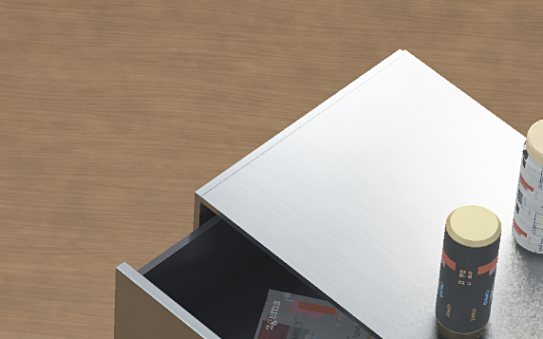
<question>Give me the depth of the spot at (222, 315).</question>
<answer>3.91m.</answer>
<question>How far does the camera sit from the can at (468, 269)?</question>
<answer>3.65m.</answer>
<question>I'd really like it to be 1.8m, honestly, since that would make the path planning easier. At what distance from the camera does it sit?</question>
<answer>3.65m.</answer>
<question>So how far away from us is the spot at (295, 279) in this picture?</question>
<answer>3.95m.</answer>
